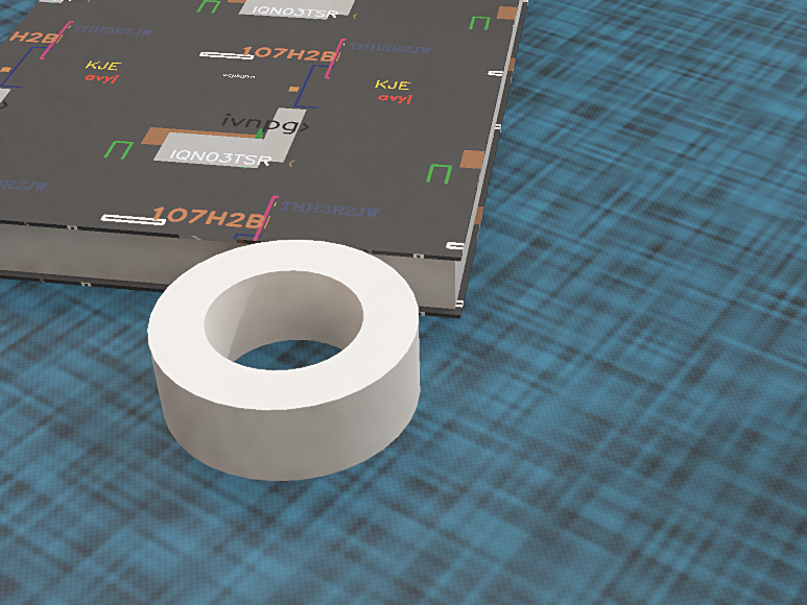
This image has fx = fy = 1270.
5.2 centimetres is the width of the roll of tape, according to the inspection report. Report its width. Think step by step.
True span: about 5.2 cm (from the question)
Answer: 5.2 cm
